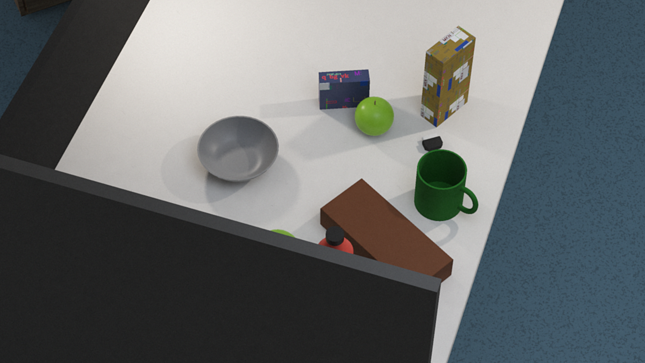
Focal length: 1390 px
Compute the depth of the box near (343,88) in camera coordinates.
The box near (343,88) sits about 253 cm away.
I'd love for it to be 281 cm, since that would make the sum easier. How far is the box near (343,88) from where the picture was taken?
Its depth is about 253 cm.
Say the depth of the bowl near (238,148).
252 cm, roughly.
